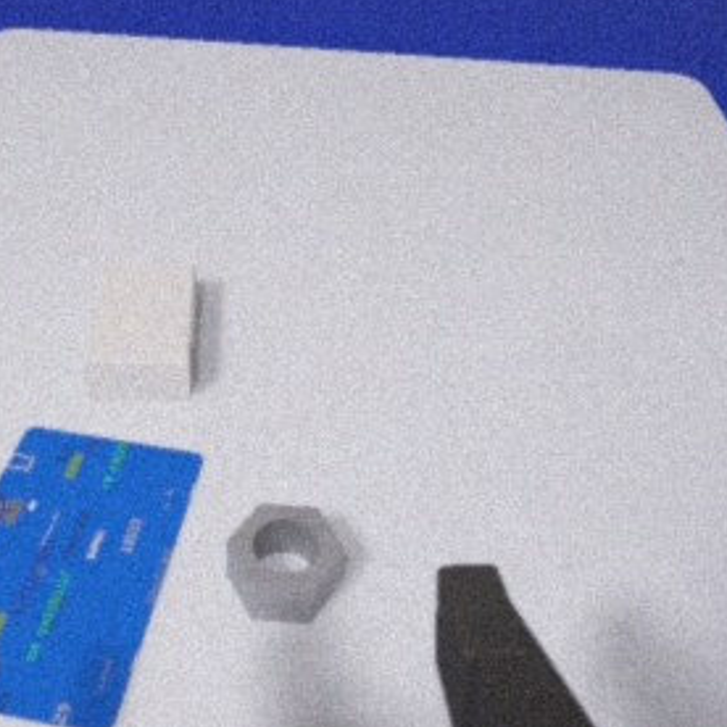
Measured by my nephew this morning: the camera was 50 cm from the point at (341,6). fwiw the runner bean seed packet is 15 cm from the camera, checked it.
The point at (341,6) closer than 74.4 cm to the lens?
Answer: Yes.
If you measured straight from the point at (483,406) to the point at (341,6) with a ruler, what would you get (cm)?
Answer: 30.4
